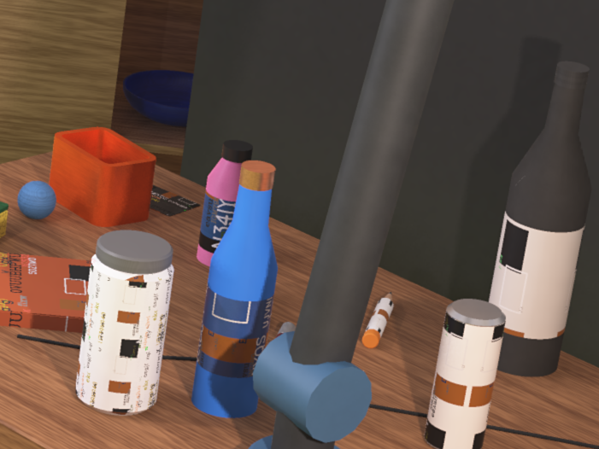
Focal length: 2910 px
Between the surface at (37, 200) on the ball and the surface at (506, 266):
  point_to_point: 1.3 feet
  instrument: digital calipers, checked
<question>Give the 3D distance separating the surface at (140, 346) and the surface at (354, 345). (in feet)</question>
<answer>0.6 feet.</answer>
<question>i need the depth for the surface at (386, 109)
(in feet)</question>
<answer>6.1 feet.</answer>
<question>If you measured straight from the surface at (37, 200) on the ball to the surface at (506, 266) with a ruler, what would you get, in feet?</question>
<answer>1.3 feet.</answer>
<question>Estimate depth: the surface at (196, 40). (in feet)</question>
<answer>11.6 feet.</answer>
